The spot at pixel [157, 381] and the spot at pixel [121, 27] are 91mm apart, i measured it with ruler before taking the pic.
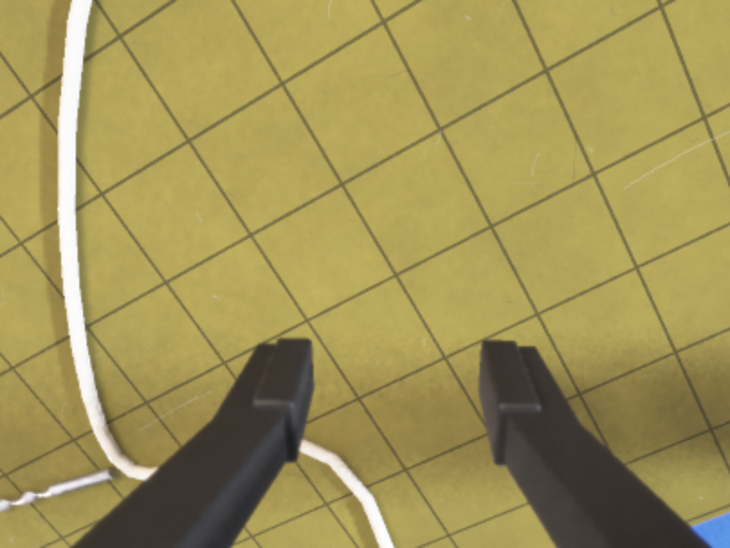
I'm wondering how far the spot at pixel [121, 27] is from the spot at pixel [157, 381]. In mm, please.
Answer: 91 mm.
